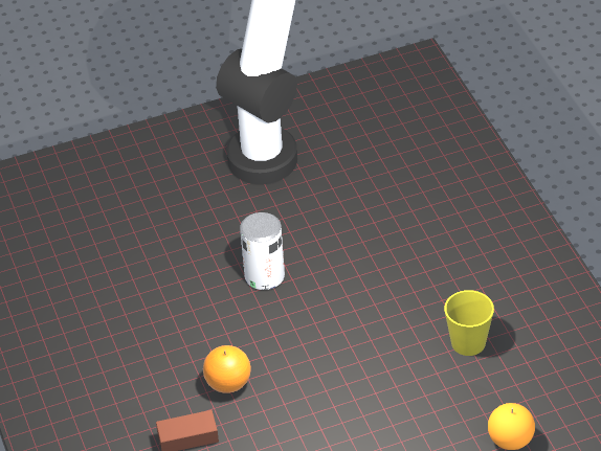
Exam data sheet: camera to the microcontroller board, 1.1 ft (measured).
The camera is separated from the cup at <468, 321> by 10.5 ft.
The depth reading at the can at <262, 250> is 10.6 ft.
